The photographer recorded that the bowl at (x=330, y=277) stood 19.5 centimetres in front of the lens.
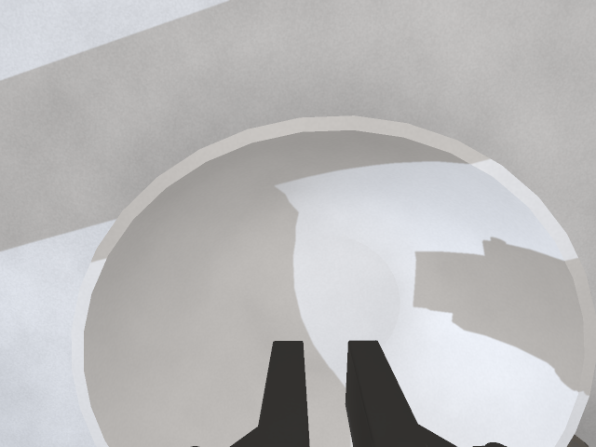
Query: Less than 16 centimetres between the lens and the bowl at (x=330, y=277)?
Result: No
